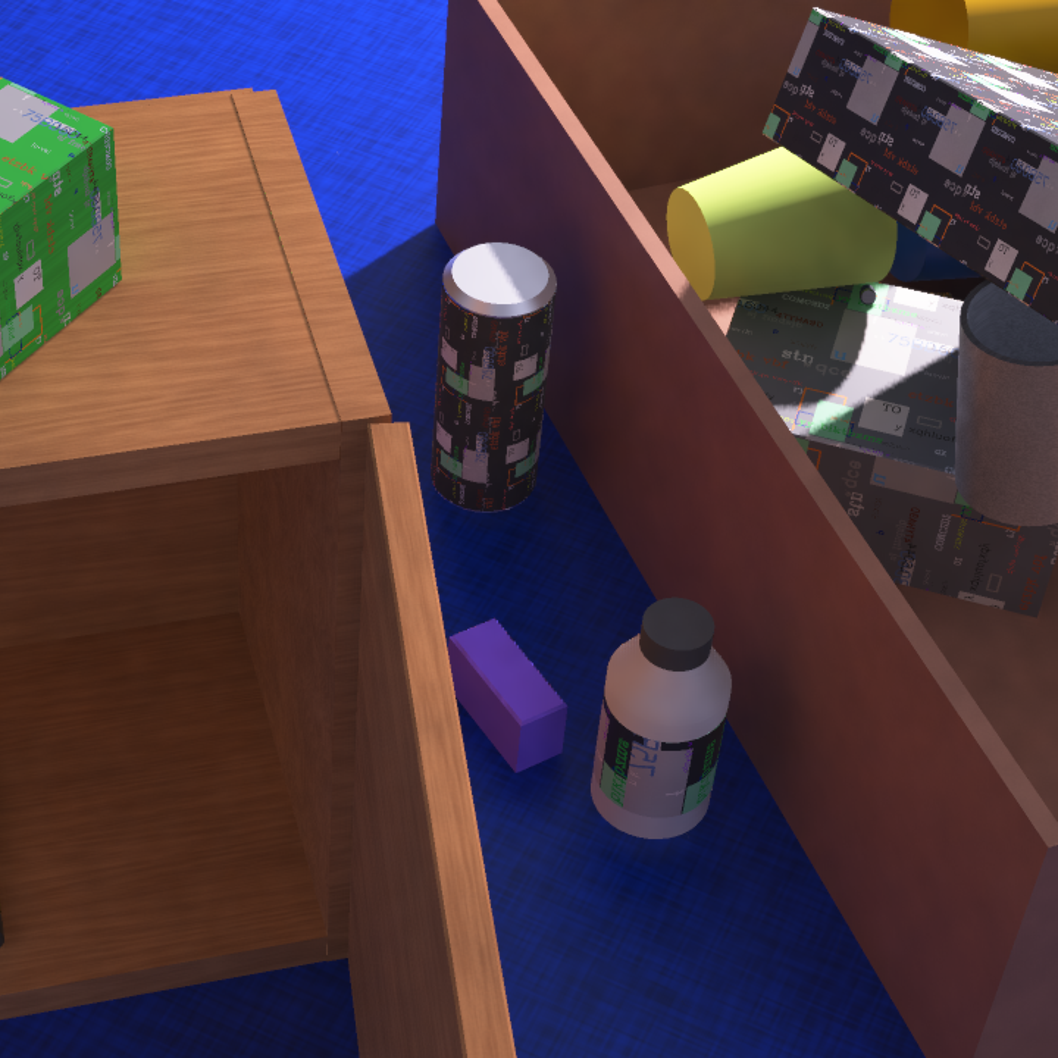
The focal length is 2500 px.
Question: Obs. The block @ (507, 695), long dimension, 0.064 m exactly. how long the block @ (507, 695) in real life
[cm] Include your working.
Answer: True size: about 6.4 cm (from the question)
There's nothing to calculate: the length is 6.4 cm.
